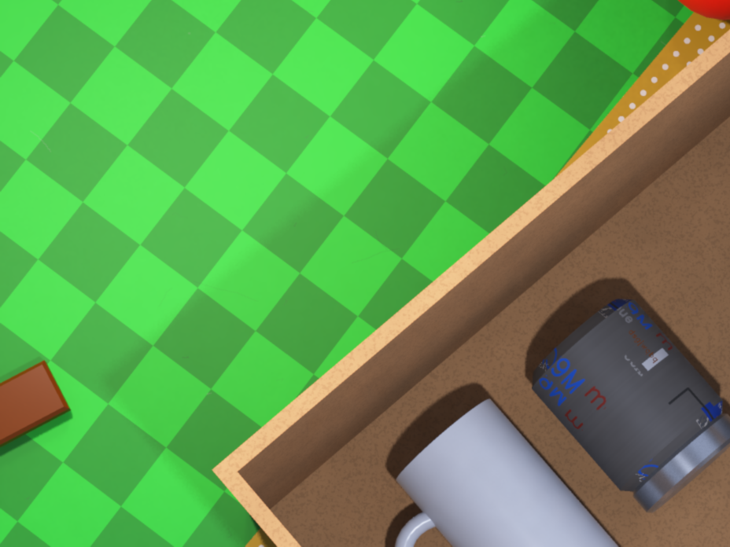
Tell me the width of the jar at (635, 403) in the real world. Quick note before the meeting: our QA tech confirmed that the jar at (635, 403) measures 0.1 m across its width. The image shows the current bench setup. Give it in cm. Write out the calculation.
True size ~ 10.0 cm (from the question)
No estimate is needed, so the answer is 10.0 cm.
